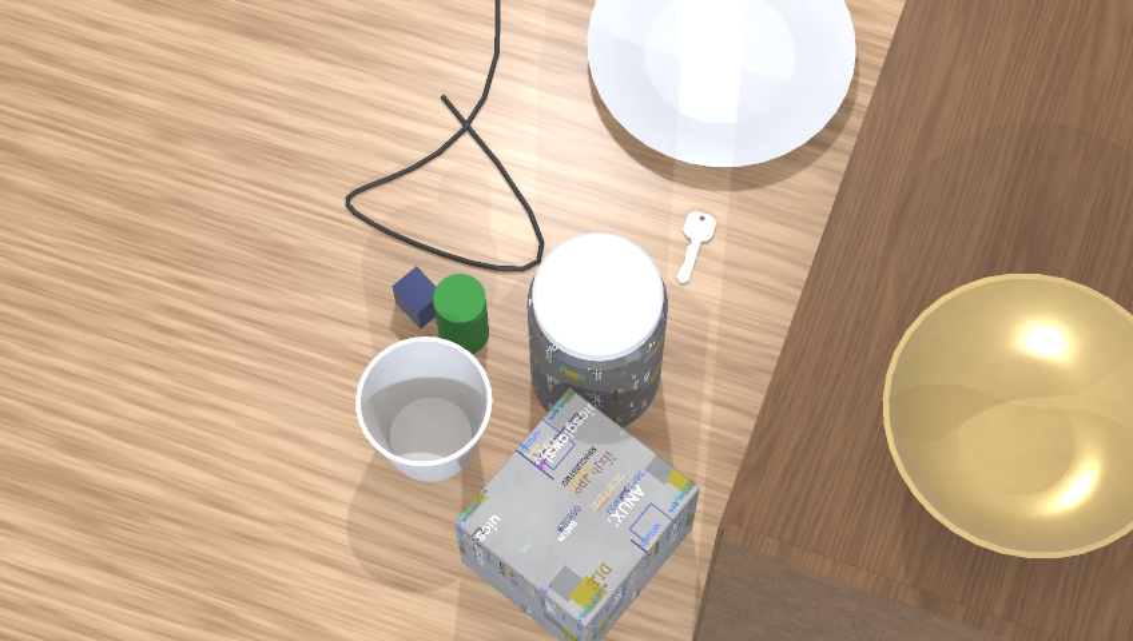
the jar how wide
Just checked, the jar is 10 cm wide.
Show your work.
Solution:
Real size = 10.0 cm (from the question)
So the width is 10.0 cm.
